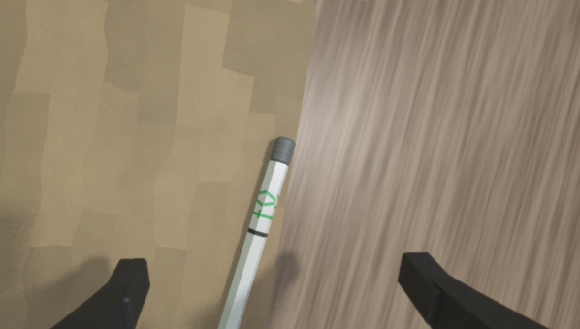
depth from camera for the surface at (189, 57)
Relative to the camera, the surface at (189, 57) sits at a depth of 14.1 centimetres.

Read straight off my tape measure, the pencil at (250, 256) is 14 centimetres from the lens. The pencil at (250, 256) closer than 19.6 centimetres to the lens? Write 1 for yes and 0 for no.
1

